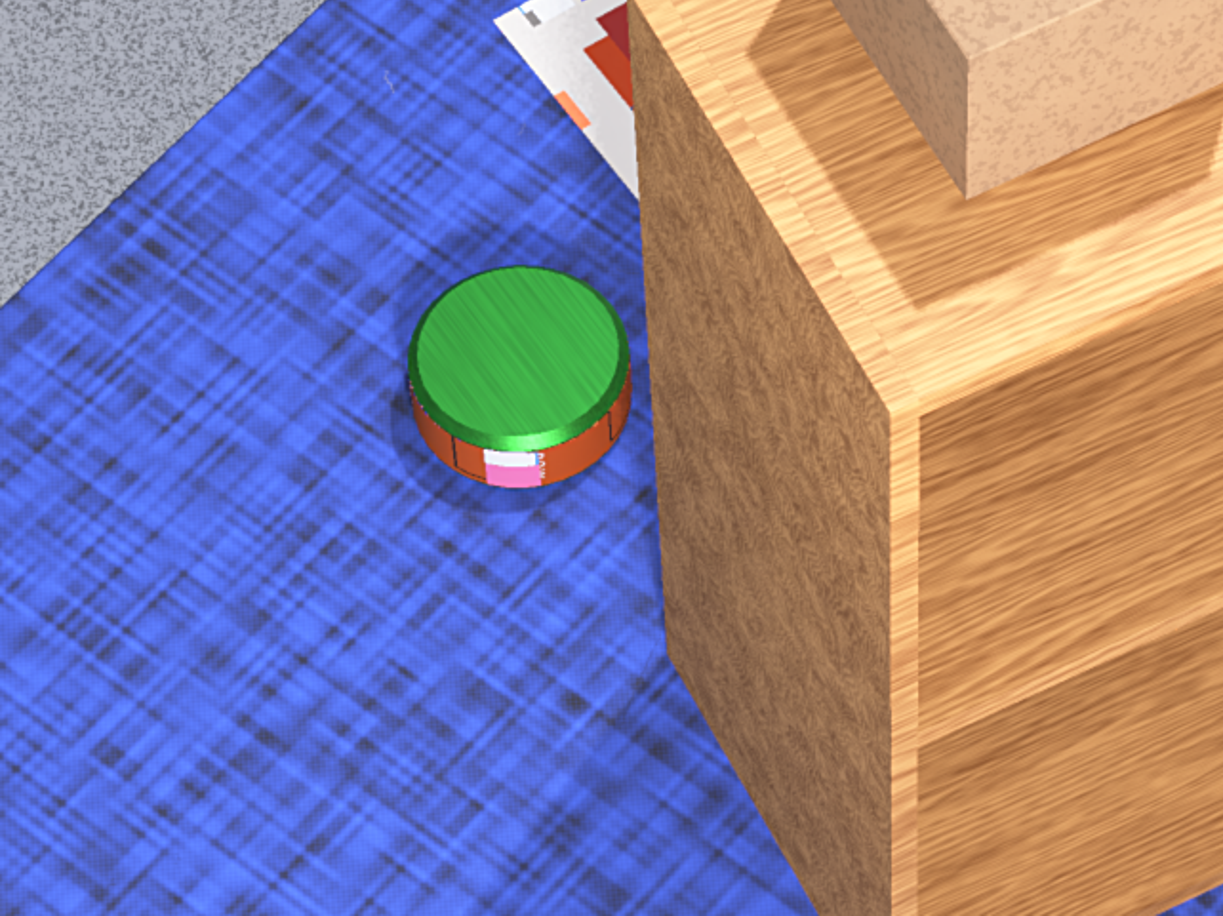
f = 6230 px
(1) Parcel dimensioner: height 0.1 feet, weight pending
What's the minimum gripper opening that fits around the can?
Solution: roughly 0.3 feet
